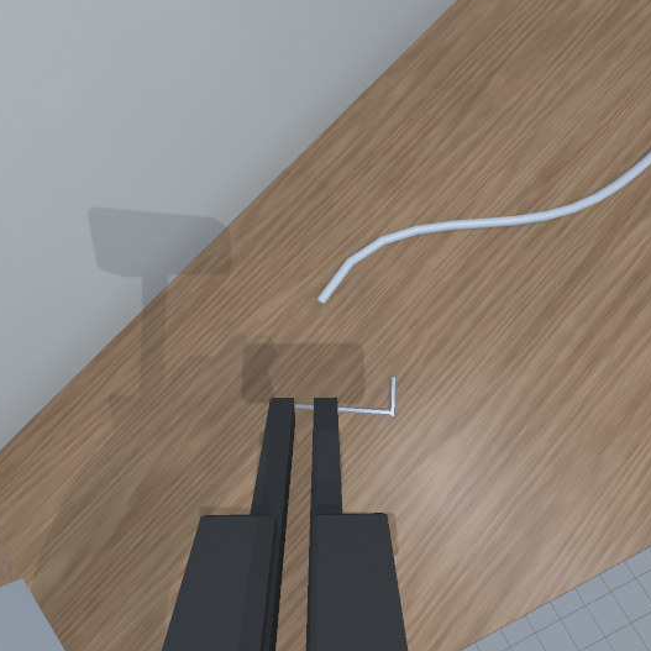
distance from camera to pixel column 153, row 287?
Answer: It's 261 millimetres away.
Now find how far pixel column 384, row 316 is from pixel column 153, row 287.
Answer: Roughly 166 millimetres.
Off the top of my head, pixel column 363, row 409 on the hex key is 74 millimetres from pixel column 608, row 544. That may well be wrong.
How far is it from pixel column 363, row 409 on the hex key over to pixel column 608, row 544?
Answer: Just about 144 millimetres.
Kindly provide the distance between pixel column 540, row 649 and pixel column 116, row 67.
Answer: They're about 340 millimetres apart.
